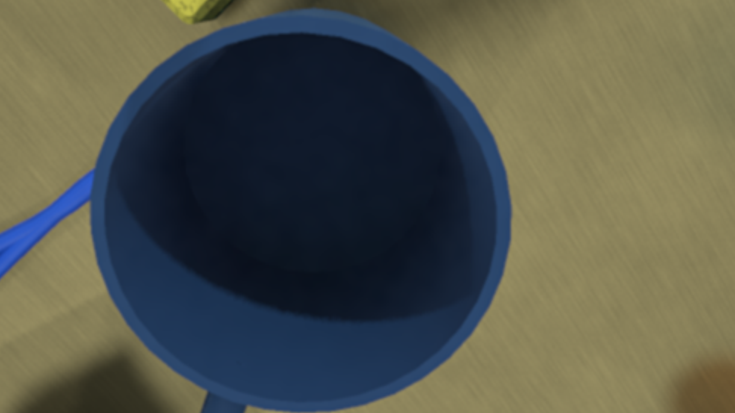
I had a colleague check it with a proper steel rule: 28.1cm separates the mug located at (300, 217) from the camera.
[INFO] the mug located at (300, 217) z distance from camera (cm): 28.1
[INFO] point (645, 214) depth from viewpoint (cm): 29.4
